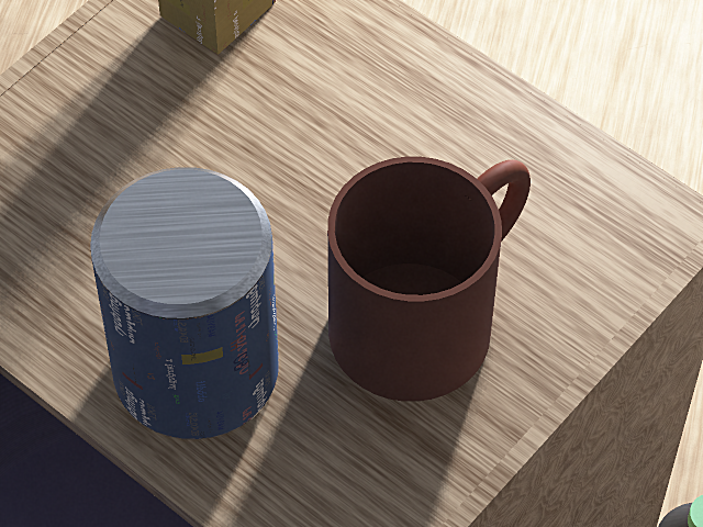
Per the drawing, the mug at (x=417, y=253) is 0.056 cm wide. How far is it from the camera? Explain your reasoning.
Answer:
0.056 cm can't be right, so I'll go by the picture.
Physical size ≈ 7.1 cm
Edge pixels: (328, 277), (495, 281)
Size in pixels = √((495 - 328)² + (281 - 277)²) = 167 px
Focal length ≈ 2170 px
Depth = focal length × physical size / size in pixels = 2170 × 7.1 / 167 = 92.3 cm
